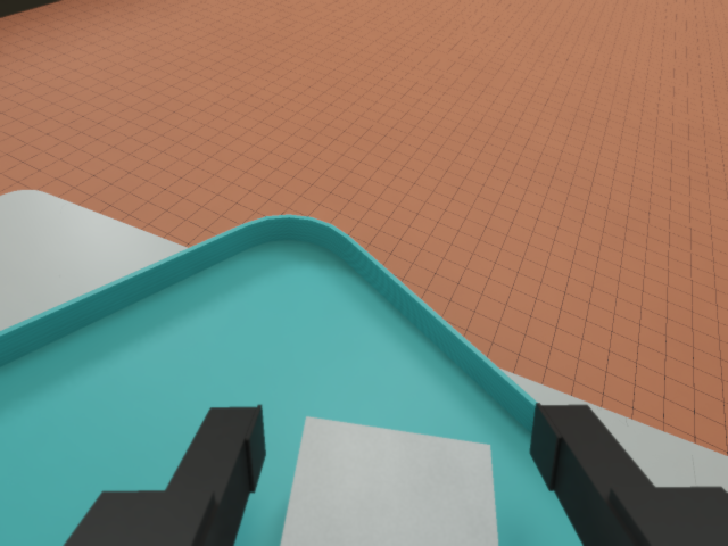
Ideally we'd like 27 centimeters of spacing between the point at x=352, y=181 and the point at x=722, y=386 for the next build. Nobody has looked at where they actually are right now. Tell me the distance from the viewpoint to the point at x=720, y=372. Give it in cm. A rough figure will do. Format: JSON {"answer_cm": 21}
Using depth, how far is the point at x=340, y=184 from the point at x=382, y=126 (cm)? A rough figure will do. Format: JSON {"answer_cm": 8}
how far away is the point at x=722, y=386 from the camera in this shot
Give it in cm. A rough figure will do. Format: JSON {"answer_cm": 21}
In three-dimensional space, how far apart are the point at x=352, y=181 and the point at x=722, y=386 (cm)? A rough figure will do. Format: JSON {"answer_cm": 22}
